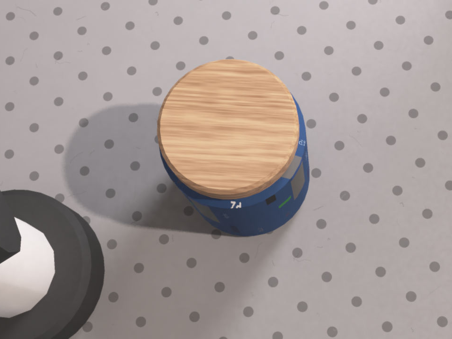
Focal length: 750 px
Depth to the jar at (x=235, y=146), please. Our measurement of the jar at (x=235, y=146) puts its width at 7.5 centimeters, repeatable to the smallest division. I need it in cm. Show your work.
True size ≈ 7.5 cm (your figure)
Edges: (182, 192), (295, 99)
Size in pixels = √((295 − 182)² + (192 − 99)²) = 146 px
Depth = focal length × true size / size in pixels = 750 × 7.5 / 146 = 38.5 cm
